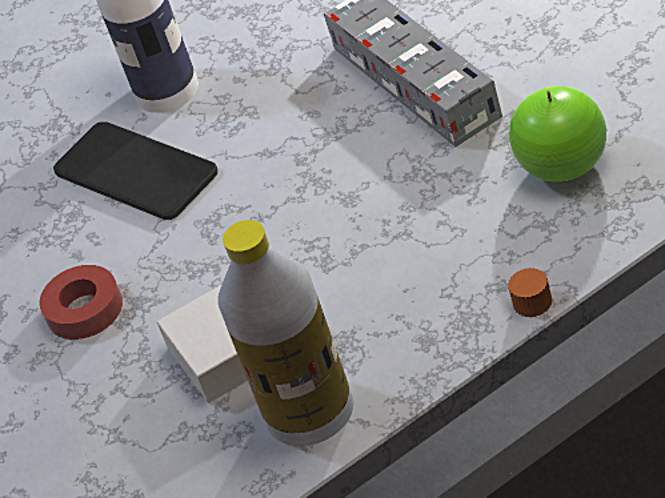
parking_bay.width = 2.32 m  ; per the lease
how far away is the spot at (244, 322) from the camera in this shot about 1.6 m
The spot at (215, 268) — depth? about 1.84 m
